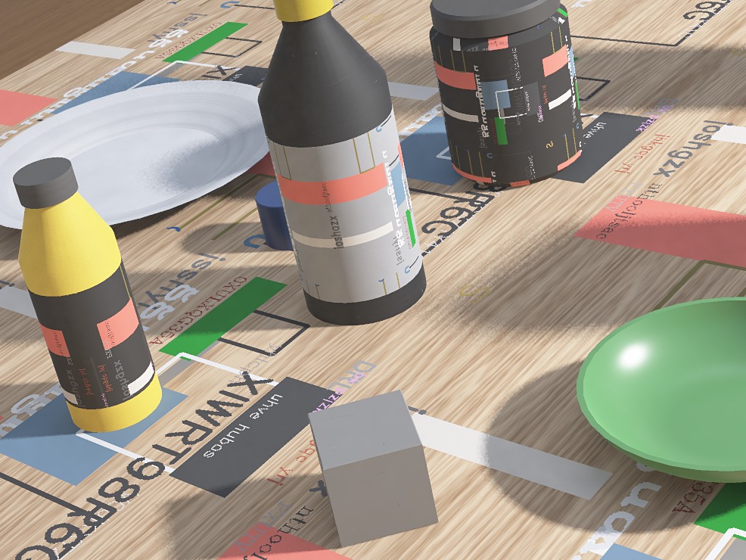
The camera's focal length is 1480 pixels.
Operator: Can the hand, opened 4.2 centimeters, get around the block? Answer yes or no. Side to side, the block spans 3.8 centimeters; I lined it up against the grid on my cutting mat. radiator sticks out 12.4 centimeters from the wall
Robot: yes
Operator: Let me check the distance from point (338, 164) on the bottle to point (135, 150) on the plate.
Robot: about 29.3 centimeters
